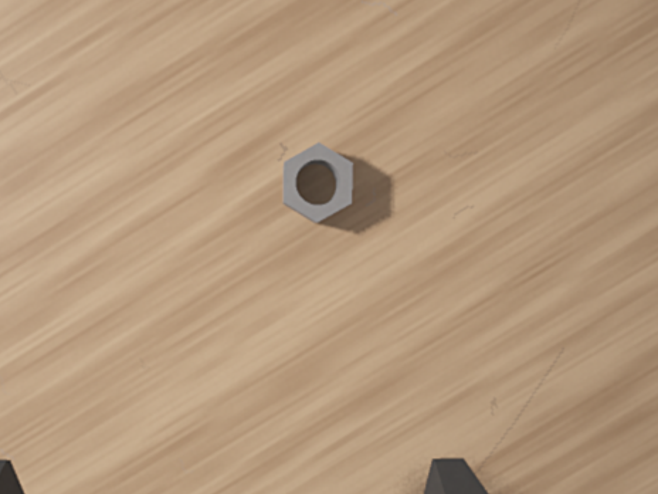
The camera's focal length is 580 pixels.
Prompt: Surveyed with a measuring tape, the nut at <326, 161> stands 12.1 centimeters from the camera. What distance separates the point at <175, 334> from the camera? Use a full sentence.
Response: The camera is separated from the point at <175, 334> by 12.6 centimeters.

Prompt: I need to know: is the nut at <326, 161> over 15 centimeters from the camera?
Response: No

